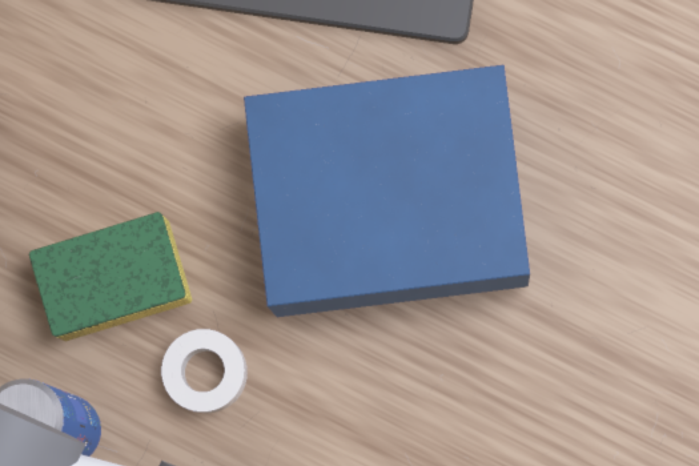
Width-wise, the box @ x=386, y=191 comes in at 0.18 m.
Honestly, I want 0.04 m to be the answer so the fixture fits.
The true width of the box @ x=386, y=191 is 0.18 m.
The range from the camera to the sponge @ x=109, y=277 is 1.36 m.
